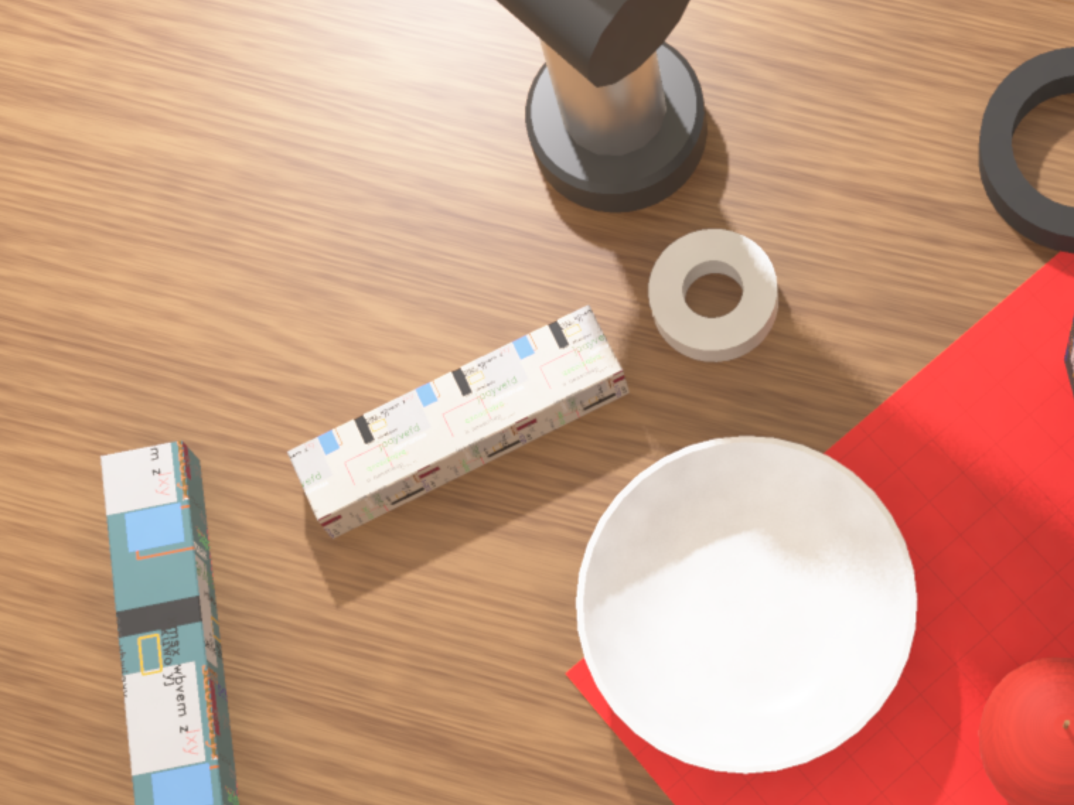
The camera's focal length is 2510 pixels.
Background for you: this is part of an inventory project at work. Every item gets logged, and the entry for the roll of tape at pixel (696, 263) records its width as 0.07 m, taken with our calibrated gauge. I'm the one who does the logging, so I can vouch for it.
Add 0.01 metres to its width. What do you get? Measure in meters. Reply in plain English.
That would be 0.08 metres.
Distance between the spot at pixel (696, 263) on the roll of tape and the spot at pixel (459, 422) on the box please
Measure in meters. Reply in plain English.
It comes to 0.16 metres.
